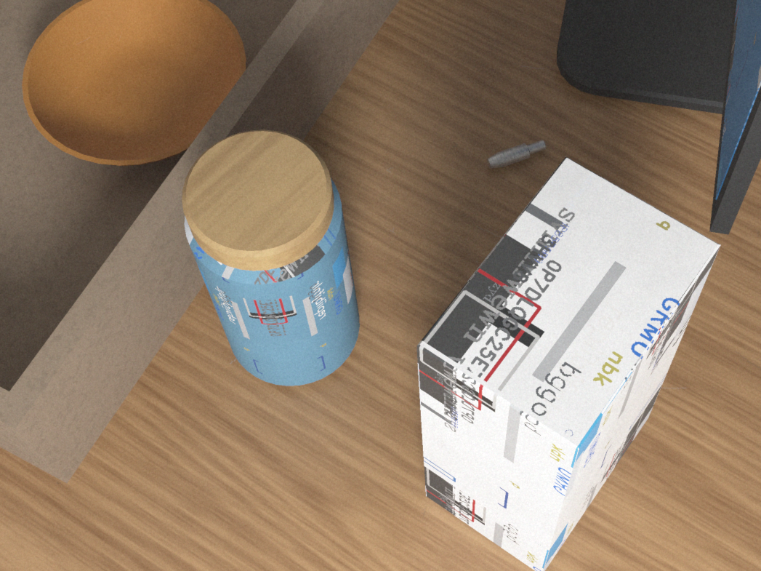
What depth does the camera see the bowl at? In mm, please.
667

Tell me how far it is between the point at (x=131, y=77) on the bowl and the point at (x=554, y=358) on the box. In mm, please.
370

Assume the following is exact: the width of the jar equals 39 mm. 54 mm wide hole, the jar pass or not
Yes

